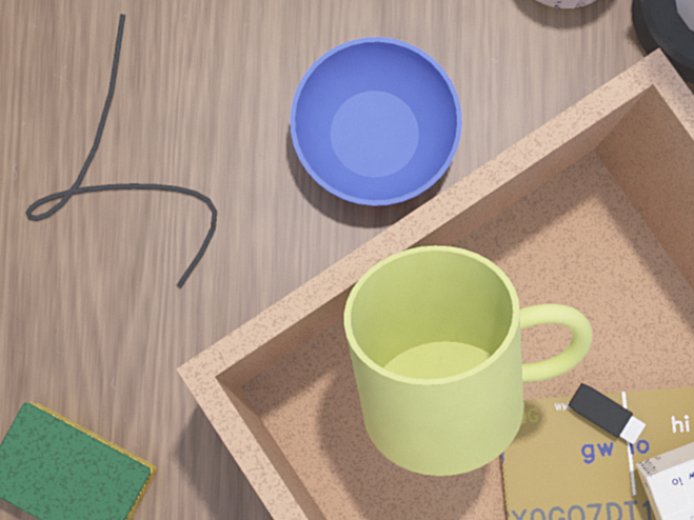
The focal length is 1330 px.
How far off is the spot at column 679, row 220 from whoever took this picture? 78.8 cm
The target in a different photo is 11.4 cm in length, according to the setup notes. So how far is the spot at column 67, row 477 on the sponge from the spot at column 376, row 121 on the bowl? 29.4 cm
